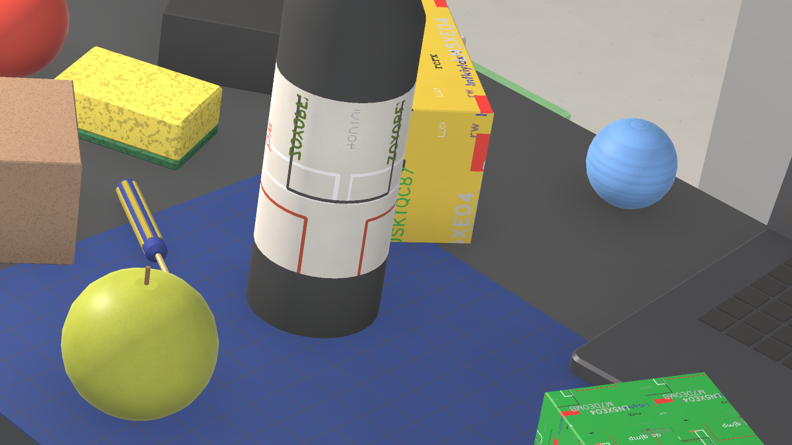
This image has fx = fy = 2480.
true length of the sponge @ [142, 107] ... 0.09 m
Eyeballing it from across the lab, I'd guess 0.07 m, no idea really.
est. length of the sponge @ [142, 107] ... 0.09 m
